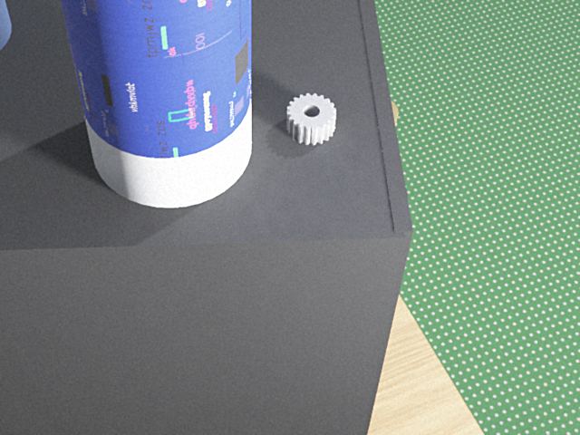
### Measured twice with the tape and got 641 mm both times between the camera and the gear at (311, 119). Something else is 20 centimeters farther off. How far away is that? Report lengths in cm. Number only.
84.1

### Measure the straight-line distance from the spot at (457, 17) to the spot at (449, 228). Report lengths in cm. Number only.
89.6

